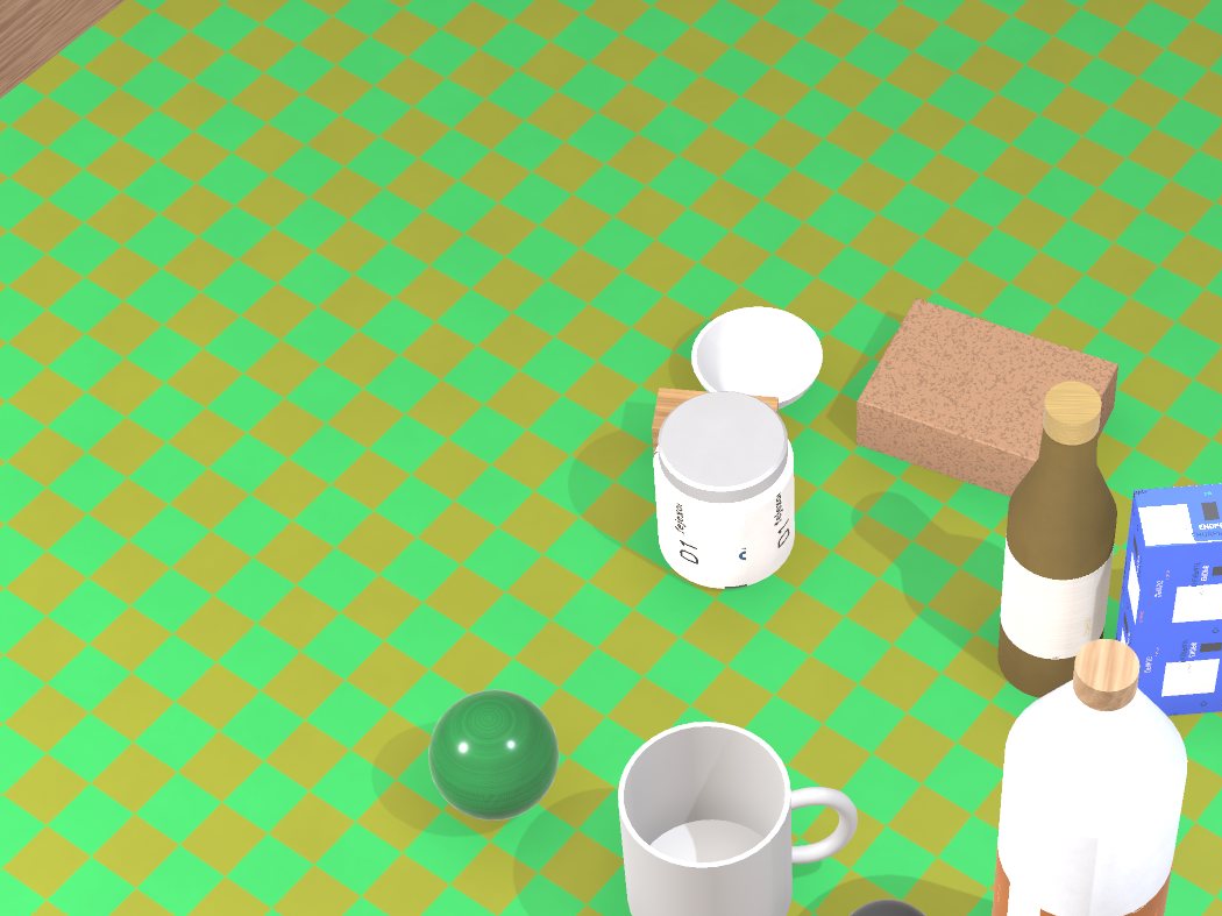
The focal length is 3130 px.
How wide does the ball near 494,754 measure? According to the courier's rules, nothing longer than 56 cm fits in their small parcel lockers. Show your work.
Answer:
Distance from the camera ≈ 172.2 cm
Edge pixels: (428, 755), (558, 755)
Apparent size = 558 - 428 = 130 px
Actual size = distance from the camera × apparent size / focal length = 172.2 × 130 / 3130 = 7.2 cm
